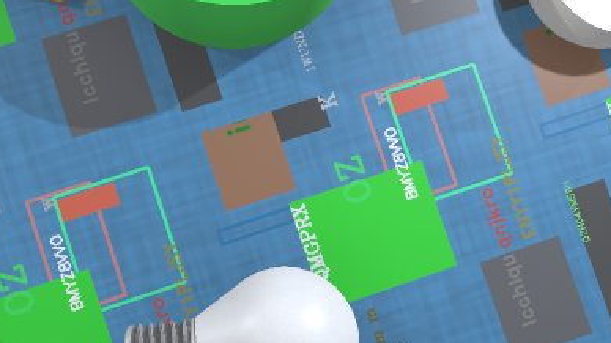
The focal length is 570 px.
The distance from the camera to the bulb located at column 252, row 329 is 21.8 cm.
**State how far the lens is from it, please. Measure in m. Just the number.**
0.218

